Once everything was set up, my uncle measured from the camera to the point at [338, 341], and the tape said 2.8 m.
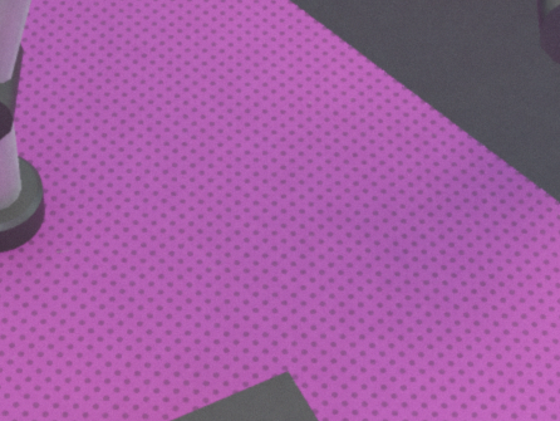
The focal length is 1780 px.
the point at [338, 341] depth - 2.8 m.
